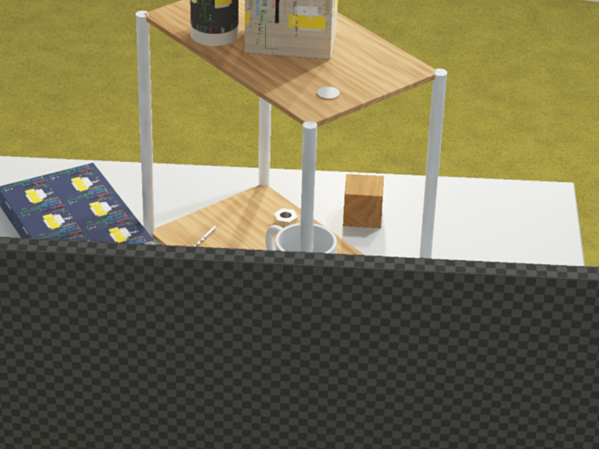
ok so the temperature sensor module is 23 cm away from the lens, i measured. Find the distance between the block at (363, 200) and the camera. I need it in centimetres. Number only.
221
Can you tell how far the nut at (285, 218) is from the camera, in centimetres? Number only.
223
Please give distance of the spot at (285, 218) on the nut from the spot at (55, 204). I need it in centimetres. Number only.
29
